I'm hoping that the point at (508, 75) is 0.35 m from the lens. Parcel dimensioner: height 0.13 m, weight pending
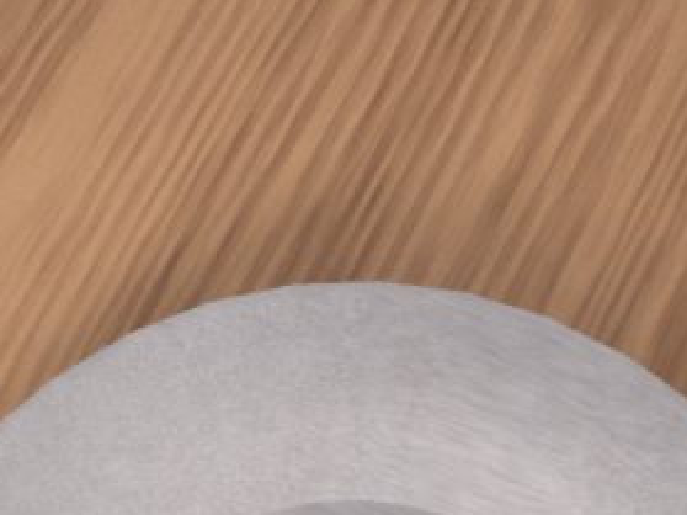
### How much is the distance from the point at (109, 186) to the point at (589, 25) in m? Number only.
0.147

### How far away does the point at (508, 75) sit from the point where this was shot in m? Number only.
0.296

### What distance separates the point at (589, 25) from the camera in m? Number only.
0.299

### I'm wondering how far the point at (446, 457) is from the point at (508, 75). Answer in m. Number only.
0.115

